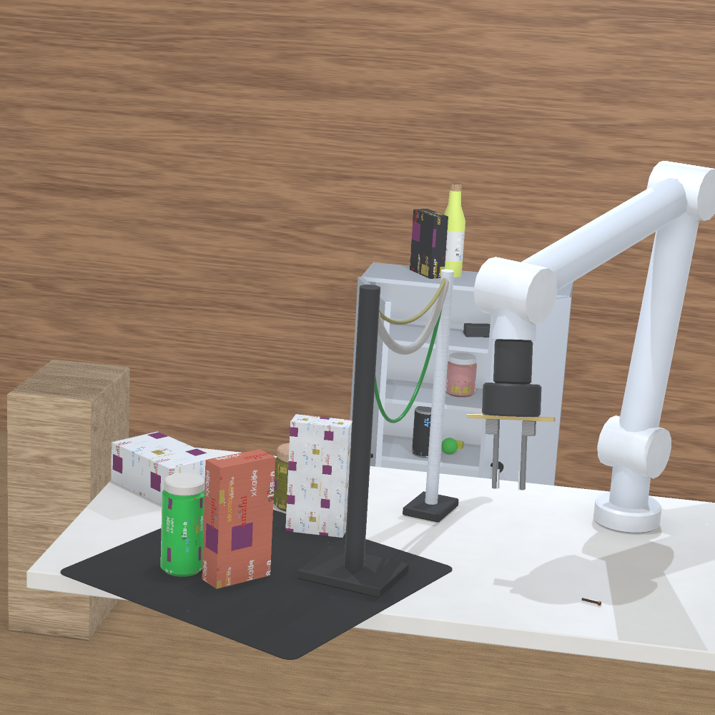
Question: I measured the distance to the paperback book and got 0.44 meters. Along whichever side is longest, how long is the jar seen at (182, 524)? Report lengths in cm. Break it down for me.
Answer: Distance ≈ 230.1 cm
Edges: (181, 576), (183, 473)
Size in the image = sqrt((183 - 181)^2 + (576 - 473)^2) = 103 px
Focal length ≈ 1610 px
Actual size = distance * size in the image / focal length = 230.1 * 103 / 1610 = 14.7 cm
